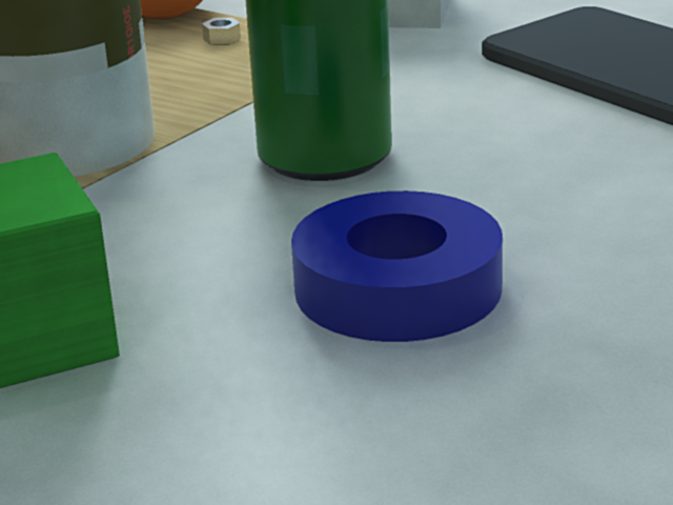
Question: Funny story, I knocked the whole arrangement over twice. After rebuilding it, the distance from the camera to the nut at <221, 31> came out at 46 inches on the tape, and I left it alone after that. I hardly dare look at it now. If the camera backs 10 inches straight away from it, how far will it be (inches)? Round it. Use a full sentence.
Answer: That comes to 56 inches.

